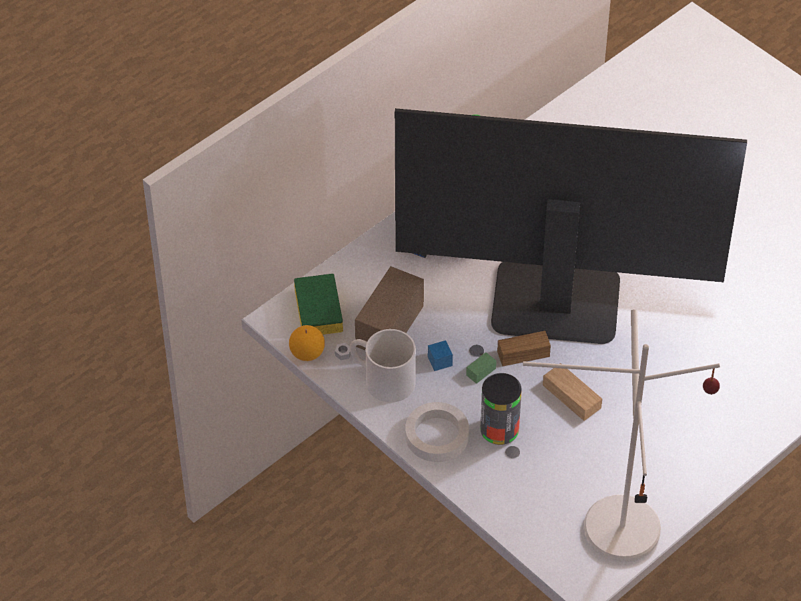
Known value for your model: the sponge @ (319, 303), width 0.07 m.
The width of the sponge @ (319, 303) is 0.07 m.
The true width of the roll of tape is 0.1 m.
